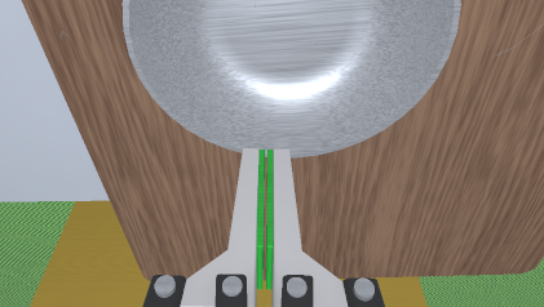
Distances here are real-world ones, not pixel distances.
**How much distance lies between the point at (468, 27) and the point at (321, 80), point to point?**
9 cm

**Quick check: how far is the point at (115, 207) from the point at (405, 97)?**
24.9 cm

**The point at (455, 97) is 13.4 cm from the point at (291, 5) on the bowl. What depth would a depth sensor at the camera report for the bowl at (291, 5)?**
22.6 cm

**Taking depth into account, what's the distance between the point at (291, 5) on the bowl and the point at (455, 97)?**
13.4 cm

